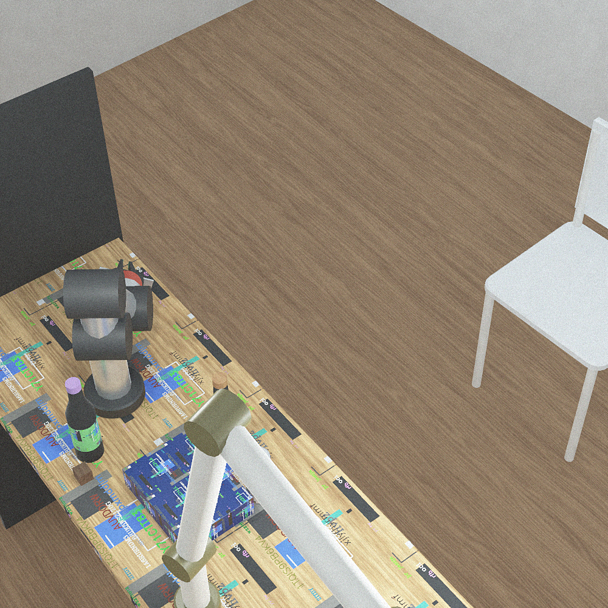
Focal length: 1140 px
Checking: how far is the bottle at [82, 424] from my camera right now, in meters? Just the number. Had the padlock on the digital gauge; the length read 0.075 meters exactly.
2.31

